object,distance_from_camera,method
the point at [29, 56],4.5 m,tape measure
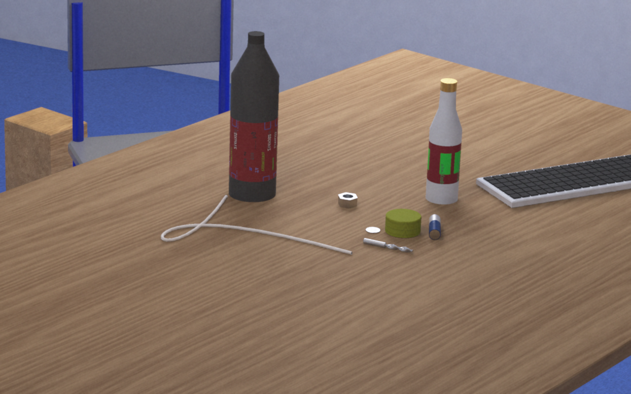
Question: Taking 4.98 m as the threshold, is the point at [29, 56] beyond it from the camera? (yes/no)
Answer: No.

